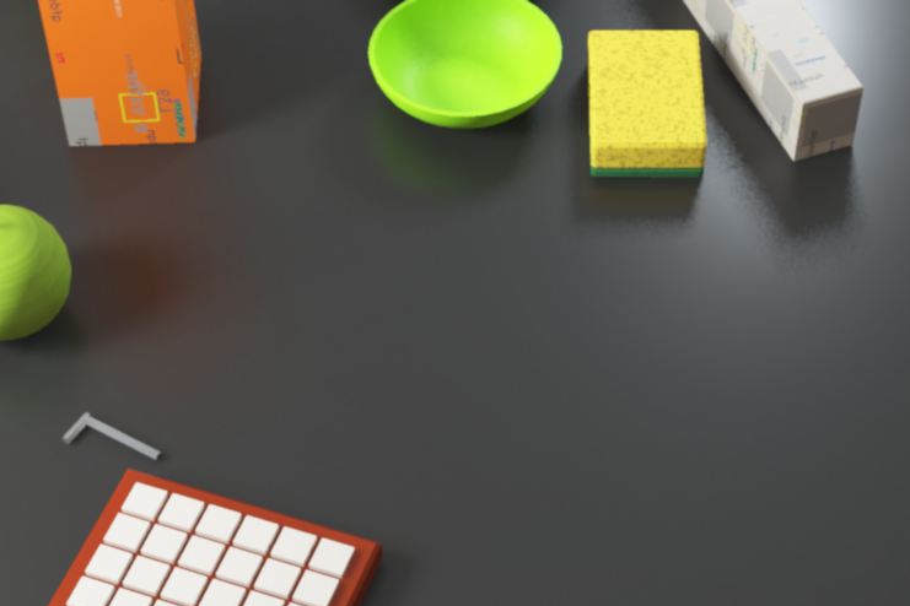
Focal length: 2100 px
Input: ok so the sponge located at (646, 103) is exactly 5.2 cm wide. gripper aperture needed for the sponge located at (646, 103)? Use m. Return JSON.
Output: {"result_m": 0.052}
